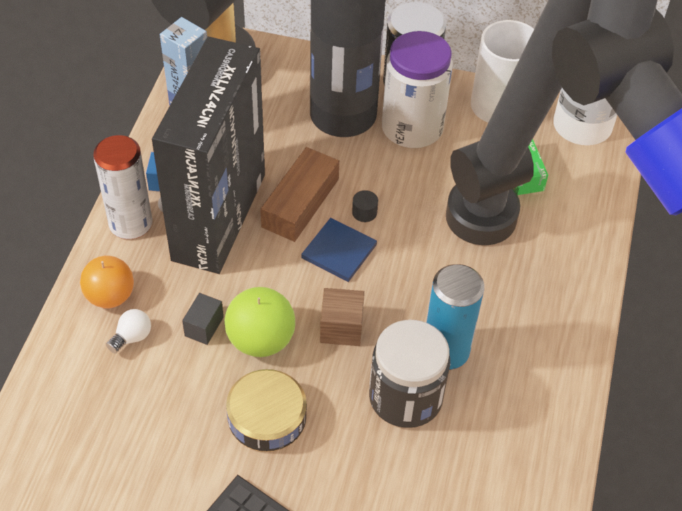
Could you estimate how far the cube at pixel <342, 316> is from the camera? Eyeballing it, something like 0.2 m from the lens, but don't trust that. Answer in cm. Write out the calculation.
Physical size ≈ 4.5 cm
Opposite edges: (320, 315), (362, 318)
Size in pixels = sqrt((362 - 320)^2 + (318 - 315)^2) = 42 px
Focal length ≈ 1150 px
Depth = focal length * physical size / size in pixels = 1150 * 4.5 / 42 = 123.2 cm
